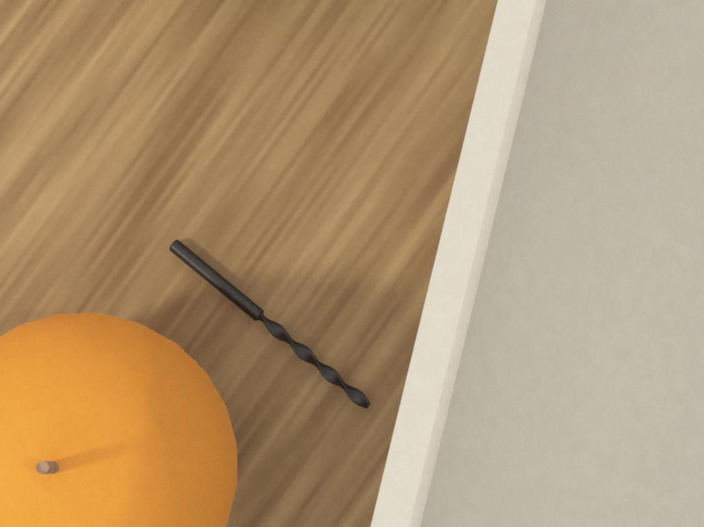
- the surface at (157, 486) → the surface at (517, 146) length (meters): 0.118
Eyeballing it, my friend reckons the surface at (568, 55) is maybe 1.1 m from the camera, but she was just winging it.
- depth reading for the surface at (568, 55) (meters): 0.443
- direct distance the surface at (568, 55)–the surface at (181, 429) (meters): 0.128
